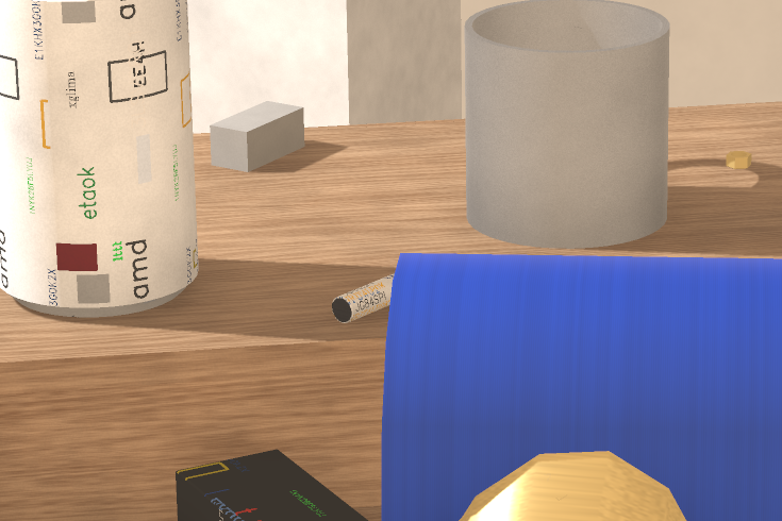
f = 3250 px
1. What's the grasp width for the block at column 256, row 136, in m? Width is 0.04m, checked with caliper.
0.04m
